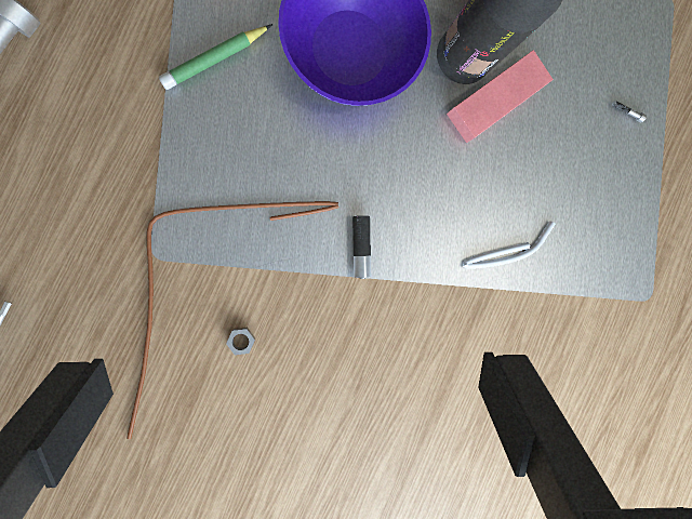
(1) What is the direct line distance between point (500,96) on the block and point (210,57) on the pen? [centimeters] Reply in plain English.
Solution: 23.6 cm
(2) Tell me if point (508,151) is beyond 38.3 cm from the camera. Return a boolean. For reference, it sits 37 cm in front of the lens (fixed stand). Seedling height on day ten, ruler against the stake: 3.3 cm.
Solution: false
